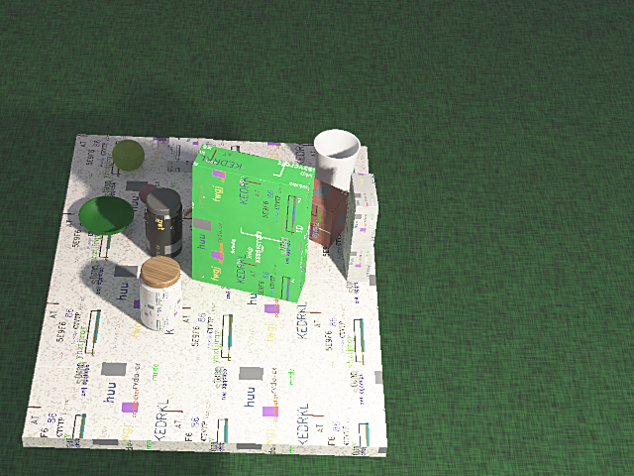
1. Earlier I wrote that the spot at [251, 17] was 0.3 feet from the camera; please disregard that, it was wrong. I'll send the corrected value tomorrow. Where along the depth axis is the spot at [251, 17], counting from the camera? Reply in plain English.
Measured from the camera, the spot at [251, 17] is 14.7 feet away.
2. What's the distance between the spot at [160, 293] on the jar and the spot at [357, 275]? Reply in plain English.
The straight-line distance between the spot at [160, 293] on the jar and the spot at [357, 275] is 1.3 feet.
